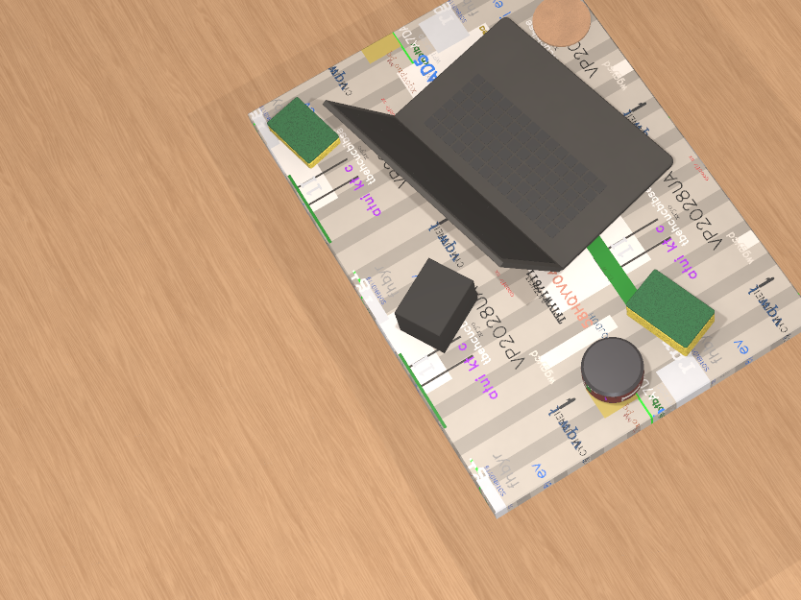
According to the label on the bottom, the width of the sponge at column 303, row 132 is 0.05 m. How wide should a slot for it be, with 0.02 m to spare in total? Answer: It works out to 0.07 m.
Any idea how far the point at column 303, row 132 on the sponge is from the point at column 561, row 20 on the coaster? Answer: It comes to 0.33 m.
